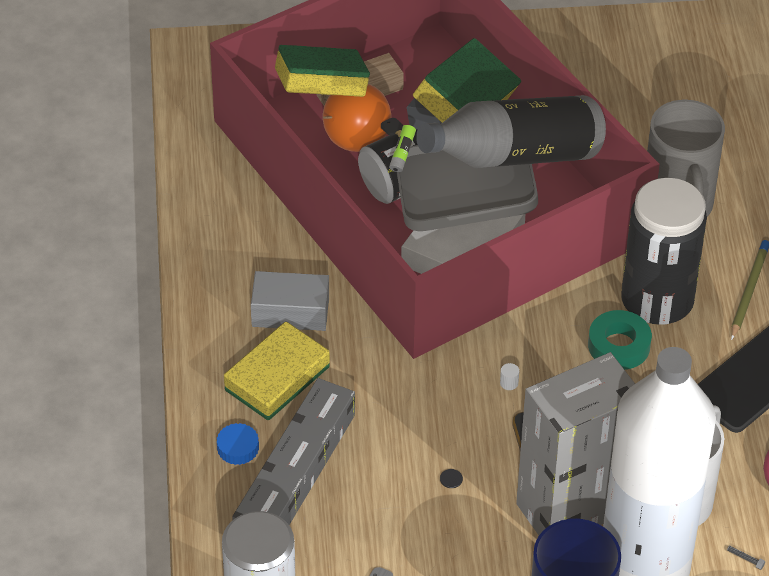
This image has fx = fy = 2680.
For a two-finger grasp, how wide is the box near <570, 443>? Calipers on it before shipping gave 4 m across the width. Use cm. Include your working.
4 m can't be right, so I'll go by the picture.
Depth ≈ 251.9 cm
Opposite edges: (522, 439), (612, 446)
Apparent size = √((612 − 522)² + (446 − 439)²) = 90 px
True size = depth × apparent size / focal length = 251.9 × 90 / 2680 = 8.5 cm
